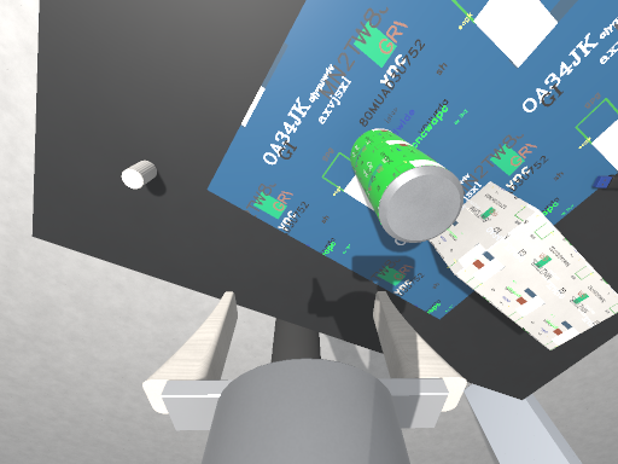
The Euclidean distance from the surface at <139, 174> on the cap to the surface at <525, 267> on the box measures 38 cm.
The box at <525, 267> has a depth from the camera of 27.5 cm.
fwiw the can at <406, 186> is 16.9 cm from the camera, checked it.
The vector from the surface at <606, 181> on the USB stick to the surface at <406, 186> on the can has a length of 29.7 cm.
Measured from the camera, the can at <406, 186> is 16.9 cm away.
